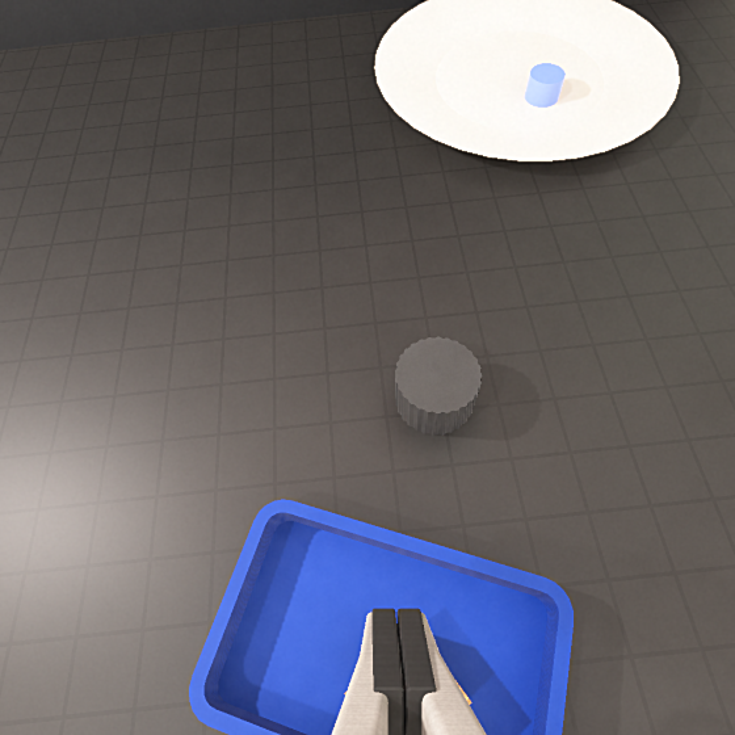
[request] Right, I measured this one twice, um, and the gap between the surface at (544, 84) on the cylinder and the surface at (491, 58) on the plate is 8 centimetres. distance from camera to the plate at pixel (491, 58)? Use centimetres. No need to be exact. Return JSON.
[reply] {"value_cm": 46}
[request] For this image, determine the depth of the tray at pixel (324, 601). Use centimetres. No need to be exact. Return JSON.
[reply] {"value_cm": 25}
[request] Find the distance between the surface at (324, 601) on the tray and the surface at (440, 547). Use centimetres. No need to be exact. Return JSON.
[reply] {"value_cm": 6}
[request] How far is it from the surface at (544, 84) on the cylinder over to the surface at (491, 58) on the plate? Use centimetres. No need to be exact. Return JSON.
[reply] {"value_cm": 8}
